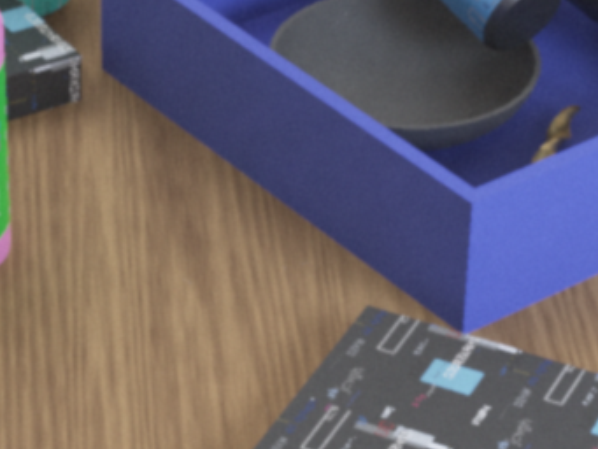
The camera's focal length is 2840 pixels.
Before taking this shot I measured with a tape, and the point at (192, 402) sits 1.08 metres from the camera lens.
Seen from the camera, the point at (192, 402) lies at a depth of 1.08 metres.
